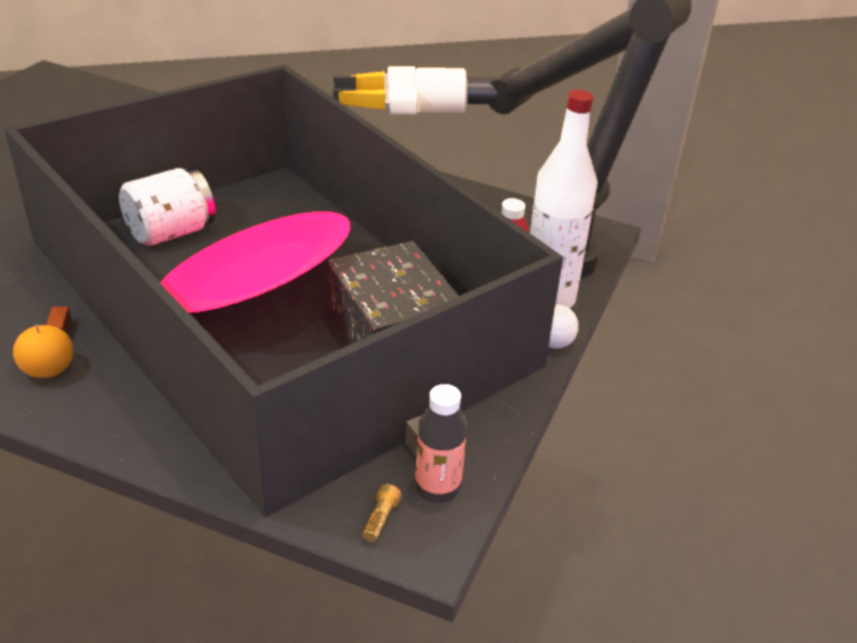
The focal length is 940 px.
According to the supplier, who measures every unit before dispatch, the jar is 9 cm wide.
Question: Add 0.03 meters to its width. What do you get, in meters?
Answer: 0.12 meters.

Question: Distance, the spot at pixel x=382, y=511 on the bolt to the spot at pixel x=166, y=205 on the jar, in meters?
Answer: 0.597 meters.

